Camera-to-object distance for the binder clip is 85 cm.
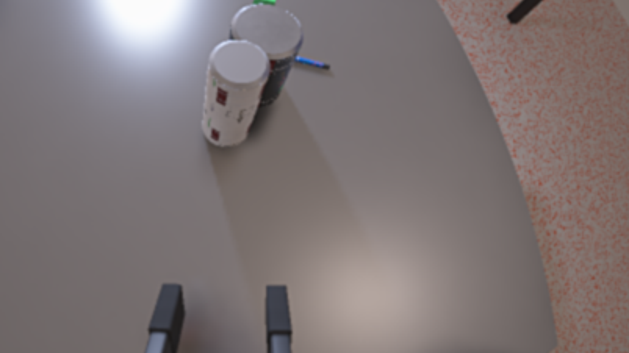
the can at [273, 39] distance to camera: 36 cm
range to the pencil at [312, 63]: 50 cm
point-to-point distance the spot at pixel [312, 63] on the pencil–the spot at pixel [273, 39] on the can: 14 cm
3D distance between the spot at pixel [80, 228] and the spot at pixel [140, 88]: 18 cm
